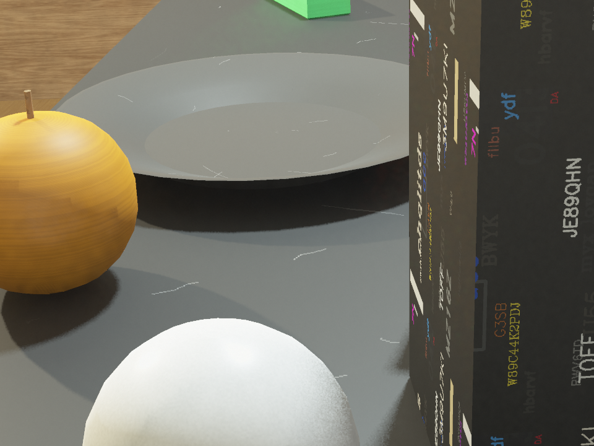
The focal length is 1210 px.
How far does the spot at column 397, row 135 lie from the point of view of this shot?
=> 58.8 cm.
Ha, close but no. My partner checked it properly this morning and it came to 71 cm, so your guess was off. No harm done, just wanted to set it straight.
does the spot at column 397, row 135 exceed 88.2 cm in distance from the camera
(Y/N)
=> N.
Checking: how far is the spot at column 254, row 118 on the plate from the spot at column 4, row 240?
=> 28.4 cm.
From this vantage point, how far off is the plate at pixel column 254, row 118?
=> 76.5 cm.
